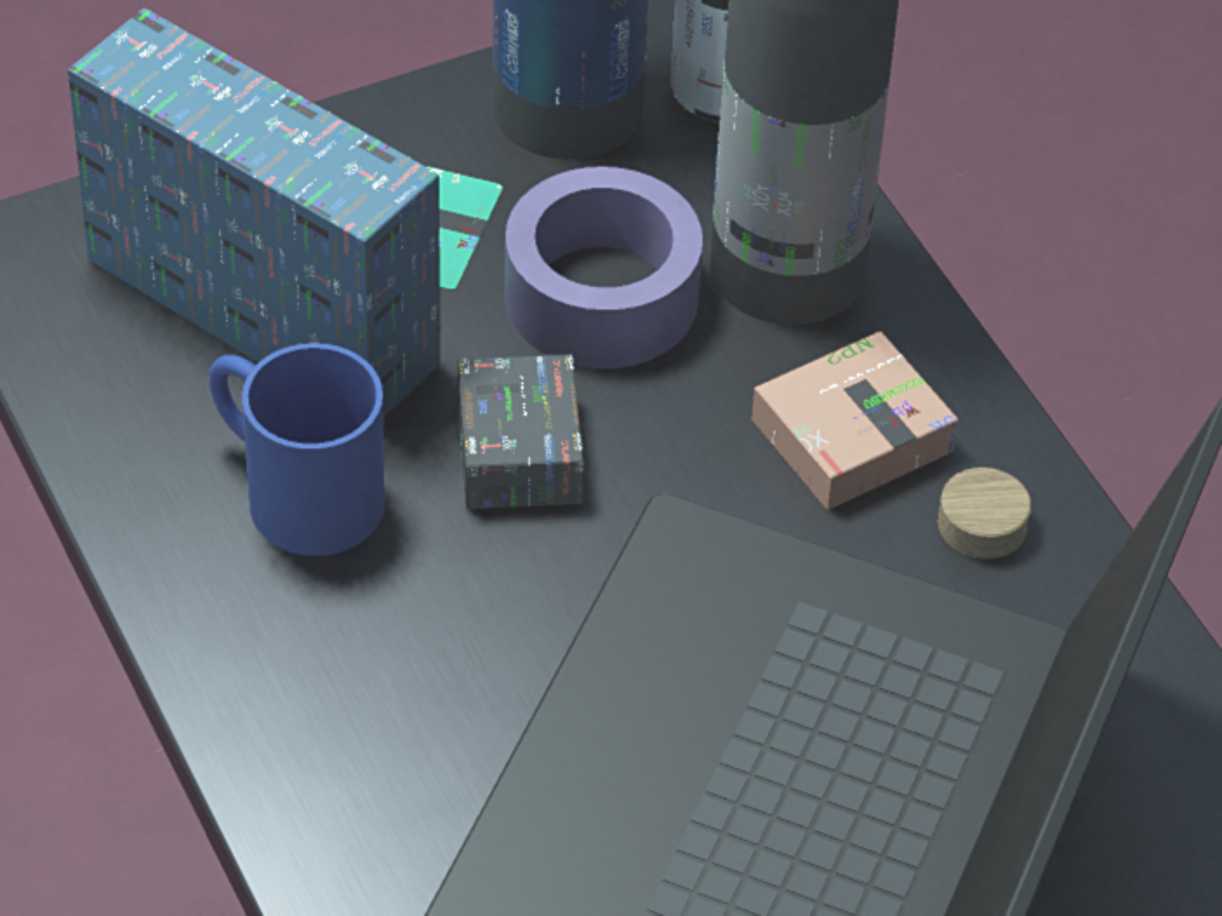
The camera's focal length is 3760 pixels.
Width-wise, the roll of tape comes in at 10cm.
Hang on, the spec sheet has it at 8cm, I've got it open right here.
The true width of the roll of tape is 8cm.
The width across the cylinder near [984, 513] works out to 3cm.
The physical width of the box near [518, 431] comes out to 5cm.
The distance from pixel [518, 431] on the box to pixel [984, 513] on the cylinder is 19cm.
